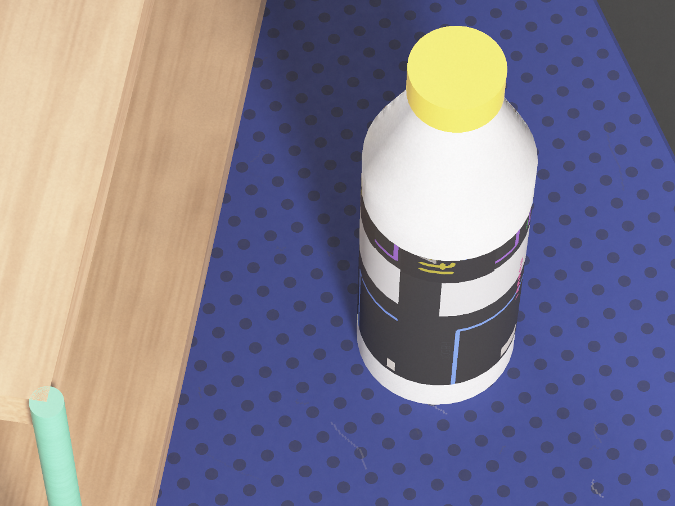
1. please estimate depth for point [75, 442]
98 cm
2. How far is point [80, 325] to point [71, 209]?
25 cm
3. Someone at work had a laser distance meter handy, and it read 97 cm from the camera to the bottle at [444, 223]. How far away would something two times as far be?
194 cm
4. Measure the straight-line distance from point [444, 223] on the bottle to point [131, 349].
16 cm
